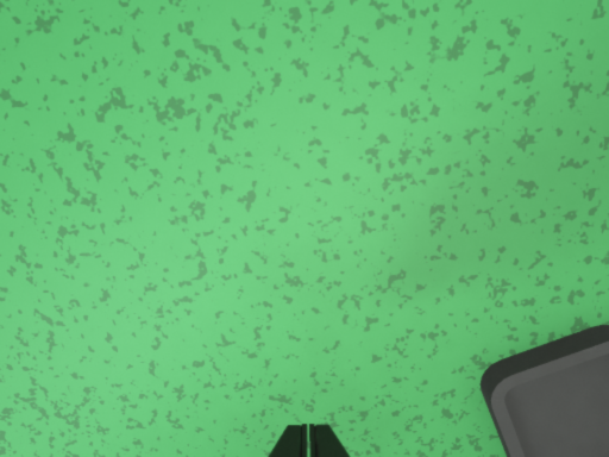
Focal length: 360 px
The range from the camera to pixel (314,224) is 184 mm.
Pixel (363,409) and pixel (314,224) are 117 mm apart.
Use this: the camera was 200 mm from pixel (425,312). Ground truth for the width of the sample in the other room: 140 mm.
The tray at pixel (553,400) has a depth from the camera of 209 mm.
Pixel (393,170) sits 180 mm from the camera.
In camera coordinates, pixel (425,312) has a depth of 200 mm.
